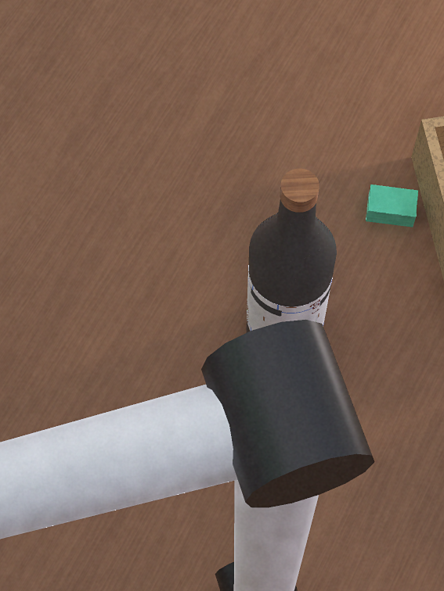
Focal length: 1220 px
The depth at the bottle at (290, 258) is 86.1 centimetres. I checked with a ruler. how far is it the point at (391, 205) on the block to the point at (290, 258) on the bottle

23.2 centimetres.

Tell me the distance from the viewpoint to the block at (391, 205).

106.4 centimetres.

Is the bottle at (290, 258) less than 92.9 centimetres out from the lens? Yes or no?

Yes.

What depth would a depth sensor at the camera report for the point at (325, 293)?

91.8 centimetres.

